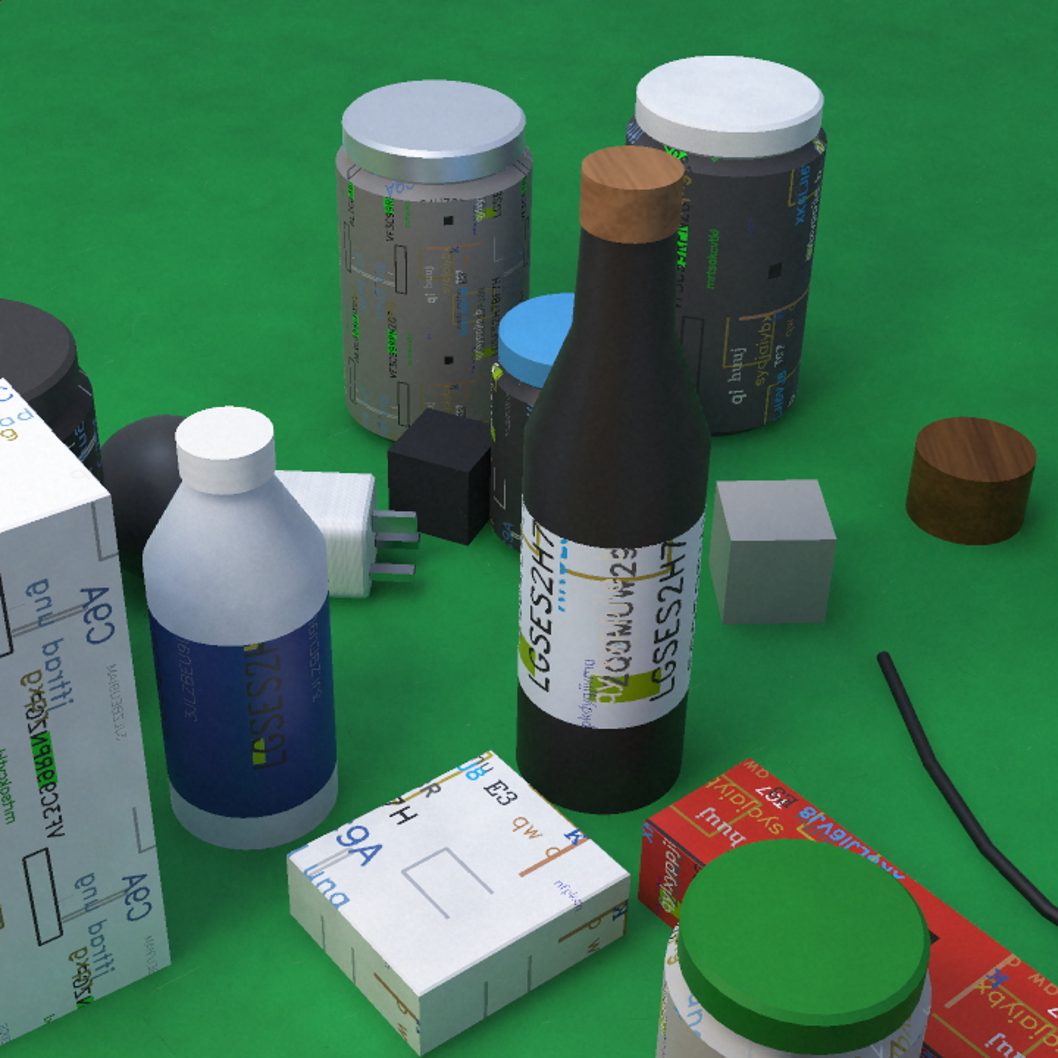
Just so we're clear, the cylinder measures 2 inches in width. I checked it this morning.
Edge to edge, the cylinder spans 2 inches.
